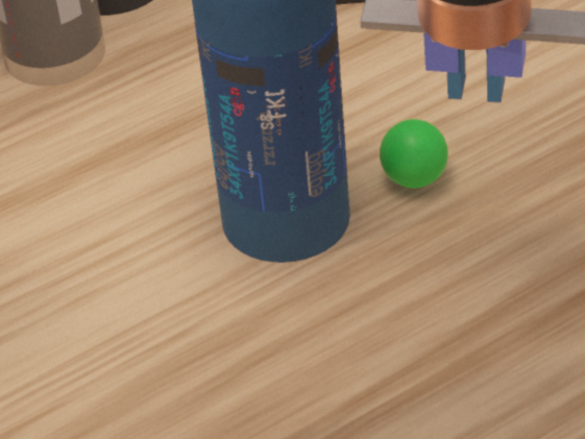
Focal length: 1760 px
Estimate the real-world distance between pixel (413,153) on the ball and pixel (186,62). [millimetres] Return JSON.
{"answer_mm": 204}
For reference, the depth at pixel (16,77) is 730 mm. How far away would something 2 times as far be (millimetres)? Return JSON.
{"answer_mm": 1460}
